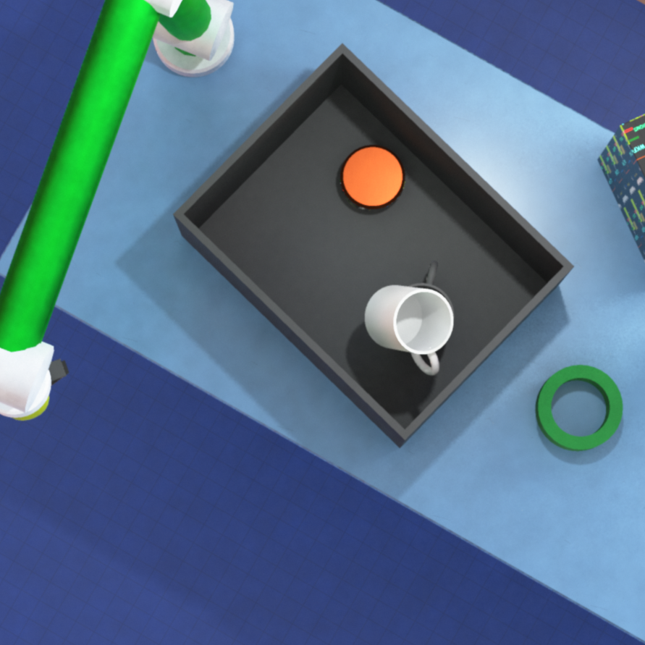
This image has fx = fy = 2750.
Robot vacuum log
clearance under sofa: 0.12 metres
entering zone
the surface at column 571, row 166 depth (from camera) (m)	3.62
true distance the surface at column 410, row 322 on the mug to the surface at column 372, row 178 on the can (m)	0.22
